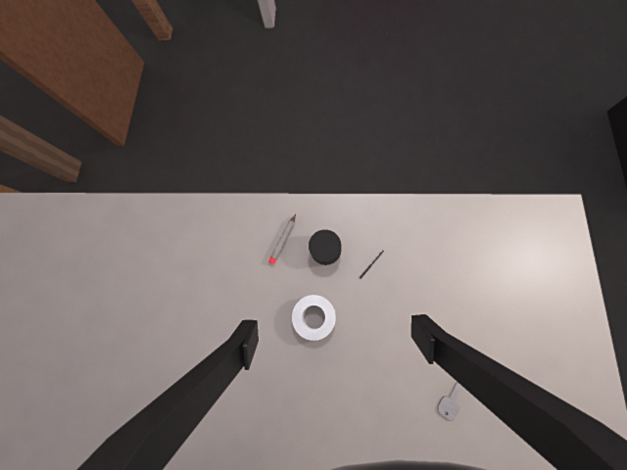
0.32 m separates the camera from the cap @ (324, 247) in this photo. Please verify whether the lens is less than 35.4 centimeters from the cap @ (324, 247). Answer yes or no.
Yes.

